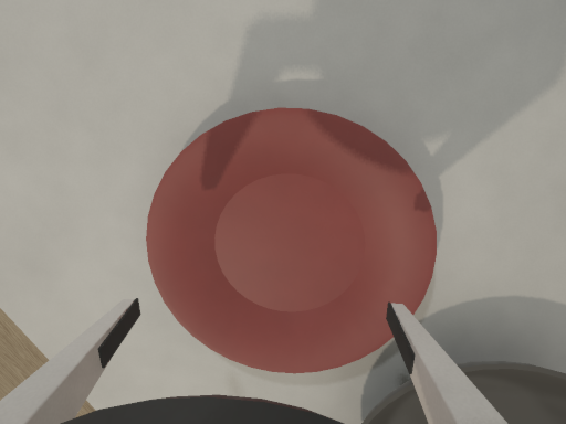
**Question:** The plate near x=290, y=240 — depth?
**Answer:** 18 centimeters

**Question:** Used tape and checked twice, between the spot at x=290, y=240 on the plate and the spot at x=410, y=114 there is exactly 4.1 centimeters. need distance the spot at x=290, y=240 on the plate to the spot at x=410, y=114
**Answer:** 4.1 centimeters

